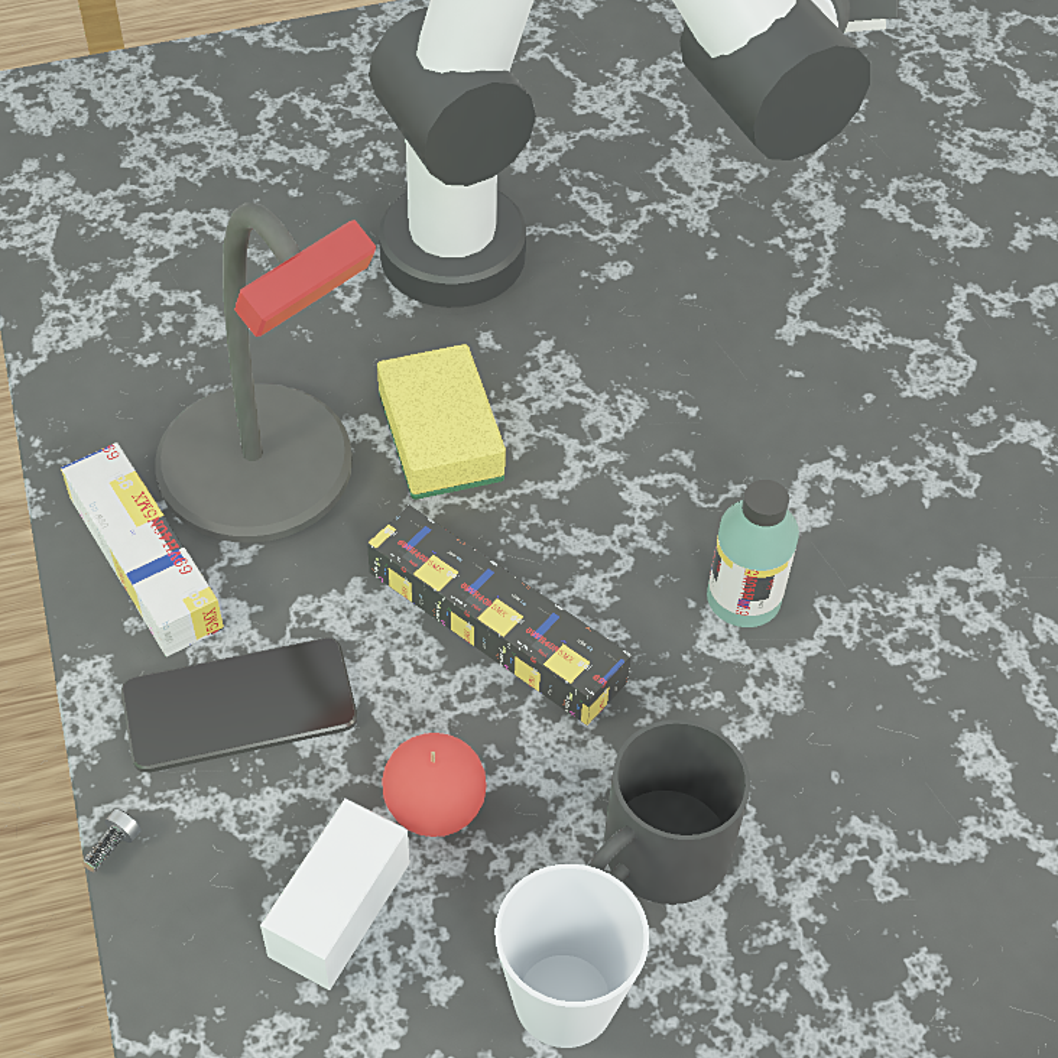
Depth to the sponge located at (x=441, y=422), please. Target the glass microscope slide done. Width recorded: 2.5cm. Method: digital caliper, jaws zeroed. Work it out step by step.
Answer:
True size ≈ 7.7 cm
Edges: (392, 436), (488, 406)
Size in pixels = sqrt((488 - 392)^2 + (436 - 406)^2) = 101 px
Focal length ≈ 1750 px
Depth = focal length * true size / size in pixels = 1750 * 7.7 / 101 = 133.4 cm
